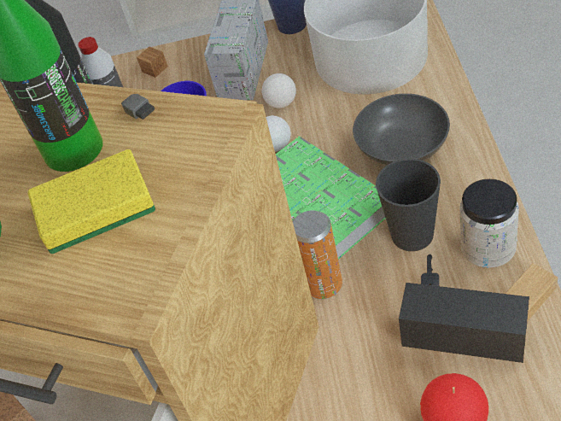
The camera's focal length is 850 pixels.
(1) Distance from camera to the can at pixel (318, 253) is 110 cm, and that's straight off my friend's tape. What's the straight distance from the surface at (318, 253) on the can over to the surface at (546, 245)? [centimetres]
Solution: 112.3
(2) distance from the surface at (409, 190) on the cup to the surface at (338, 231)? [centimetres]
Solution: 11.6
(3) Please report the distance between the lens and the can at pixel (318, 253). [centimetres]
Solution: 110
